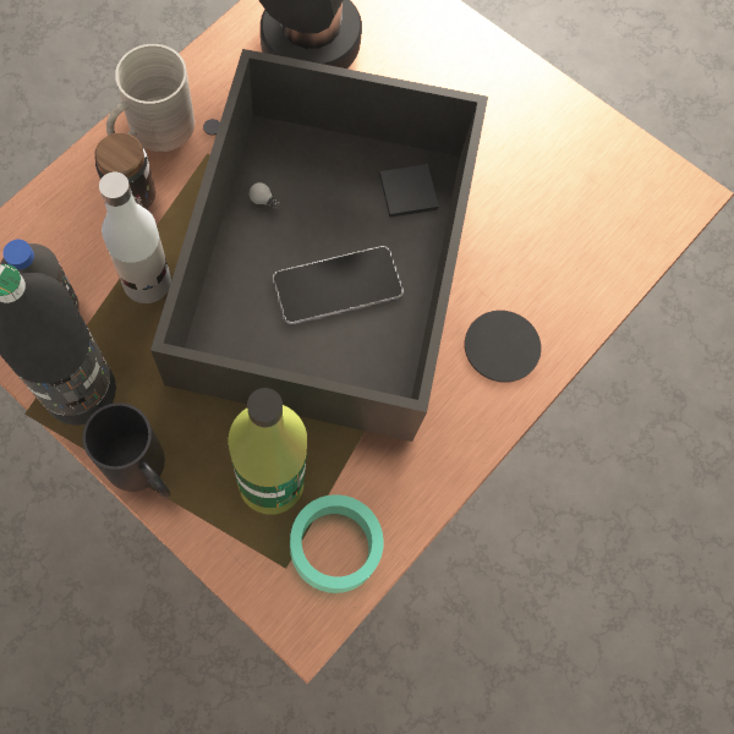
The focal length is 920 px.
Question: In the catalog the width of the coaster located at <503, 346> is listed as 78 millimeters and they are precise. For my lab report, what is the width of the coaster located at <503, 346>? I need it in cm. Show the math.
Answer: Real span ~ 7.8 cm (as stated)
So the width is 7.8 cm.
